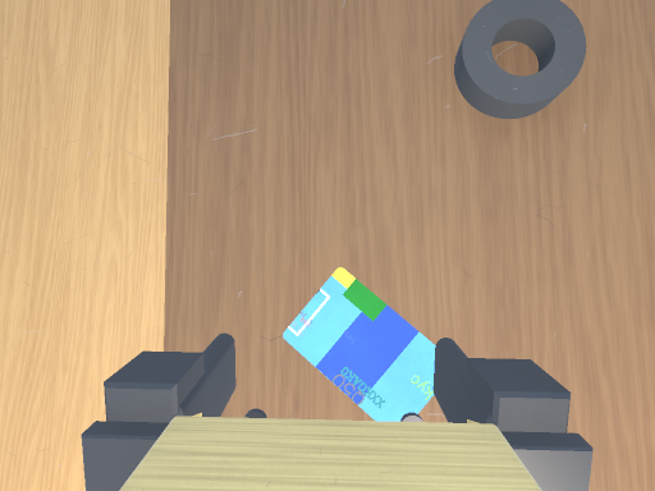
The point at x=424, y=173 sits 8.4 inches from the camera.
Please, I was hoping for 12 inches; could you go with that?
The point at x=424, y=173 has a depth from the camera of 8.4 inches.
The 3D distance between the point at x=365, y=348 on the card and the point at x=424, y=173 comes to 4.2 inches.
